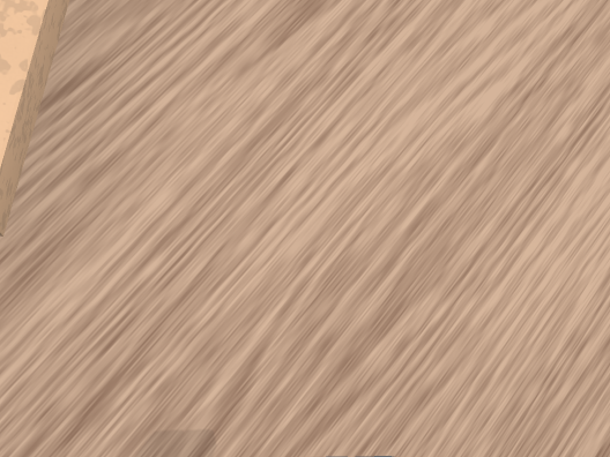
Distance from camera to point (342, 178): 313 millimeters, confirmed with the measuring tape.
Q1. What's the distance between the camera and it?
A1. 313 millimeters from the camera.

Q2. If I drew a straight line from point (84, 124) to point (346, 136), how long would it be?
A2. It comes to 99 millimeters.

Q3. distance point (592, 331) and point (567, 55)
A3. 124 millimeters

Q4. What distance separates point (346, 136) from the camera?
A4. 316 millimeters from the camera.

